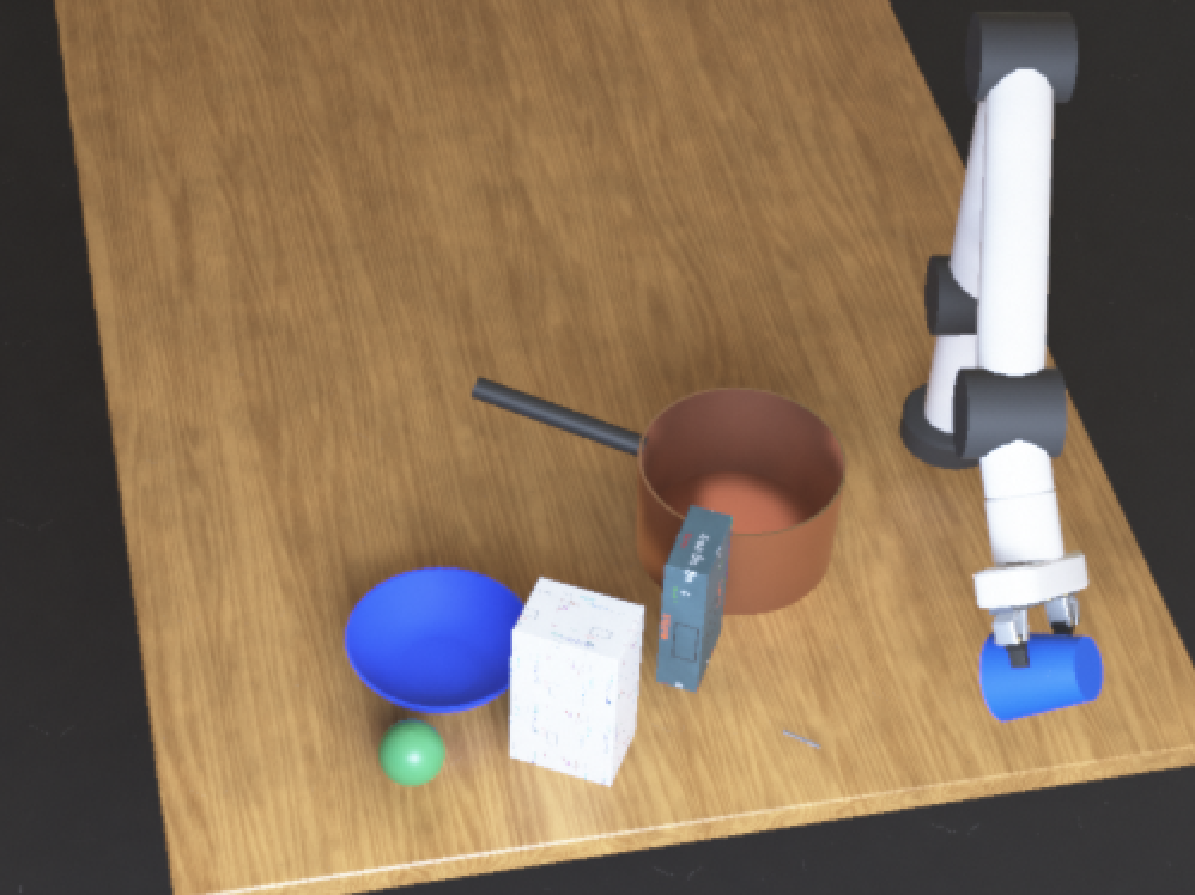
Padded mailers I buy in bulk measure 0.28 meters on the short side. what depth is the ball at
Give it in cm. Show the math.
True size ≈ 5.7 cm
Edges: (379, 753), (444, 753)
Apparent size = 444 - 379 = 65 px
Focal length ≈ 2760 px
Distance from the camera = focal length * true size / apparent size = 2760 * 5.7 / 65 = 242.0 cm
